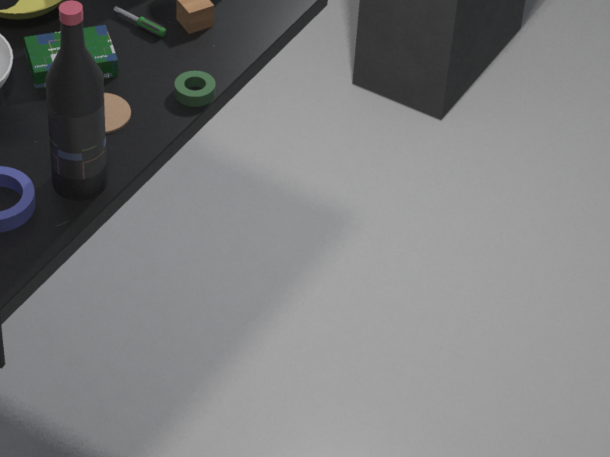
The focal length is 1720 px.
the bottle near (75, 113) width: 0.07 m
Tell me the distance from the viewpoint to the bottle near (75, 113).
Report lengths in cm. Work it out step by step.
Actual size = 7.0 cm (given)
Opposite edges: (47, 102), (104, 99)
Apparent size = √((104 - 47)² + (102 - 99)²) = 57 px
Depth = focal length · actual size / apparent size = 1720 · 7.0 / 57 = 211.2 cm
